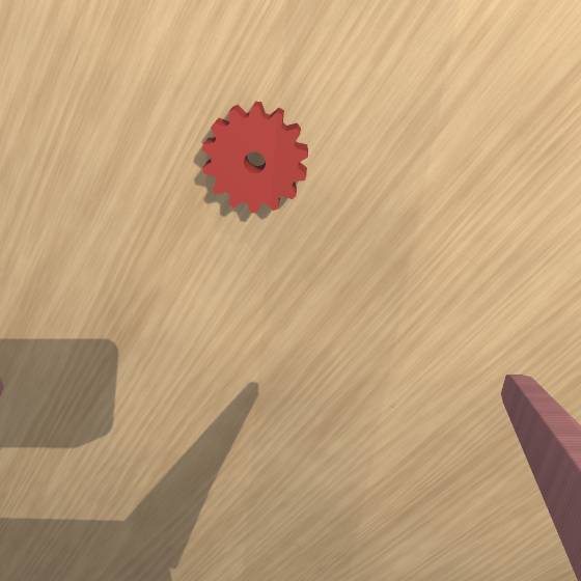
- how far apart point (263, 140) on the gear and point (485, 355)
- About 15.9 centimetres
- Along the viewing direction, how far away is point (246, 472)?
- About 30.5 centimetres
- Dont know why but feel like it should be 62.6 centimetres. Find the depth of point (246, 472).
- About 30.5 centimetres
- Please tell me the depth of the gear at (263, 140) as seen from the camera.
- About 18.8 centimetres
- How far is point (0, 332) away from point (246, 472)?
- About 16.5 centimetres
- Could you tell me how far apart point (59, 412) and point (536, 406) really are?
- About 27.2 centimetres
